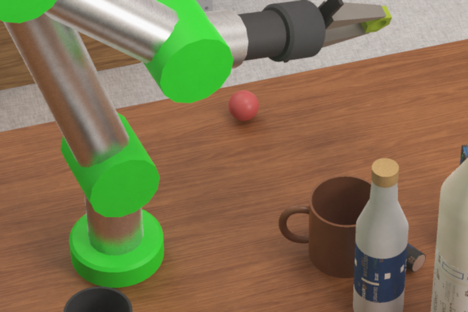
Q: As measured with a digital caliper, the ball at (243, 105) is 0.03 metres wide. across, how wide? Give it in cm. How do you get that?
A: Physical span ≈ 3.0 cm (given)
So the width is 3.0 cm.
